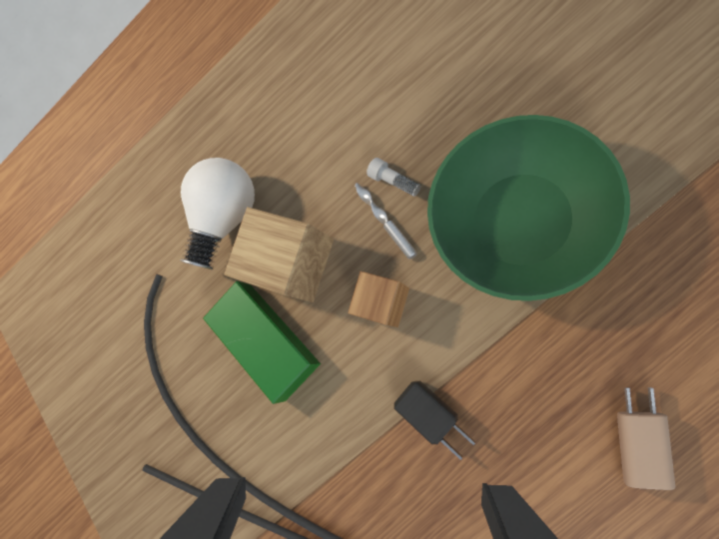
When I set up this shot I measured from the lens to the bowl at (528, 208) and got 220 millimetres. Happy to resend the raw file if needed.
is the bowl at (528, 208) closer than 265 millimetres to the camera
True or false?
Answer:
true
